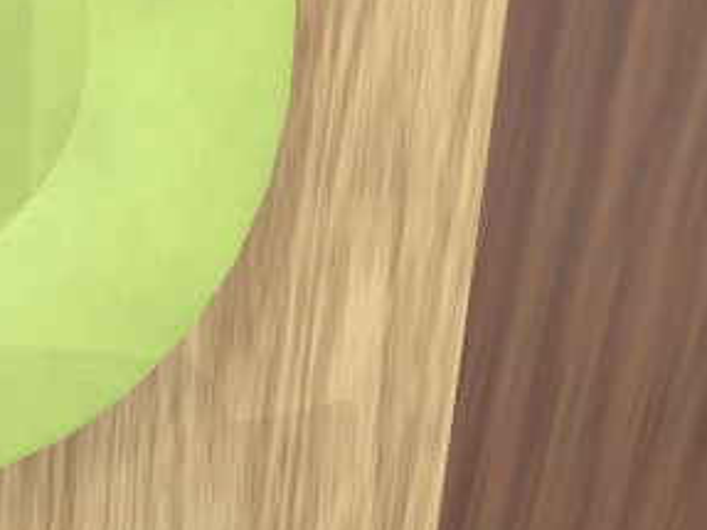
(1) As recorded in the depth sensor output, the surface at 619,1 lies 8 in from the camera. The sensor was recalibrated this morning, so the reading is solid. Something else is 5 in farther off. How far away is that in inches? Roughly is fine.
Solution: 13 in
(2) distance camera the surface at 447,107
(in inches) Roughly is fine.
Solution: 8 in
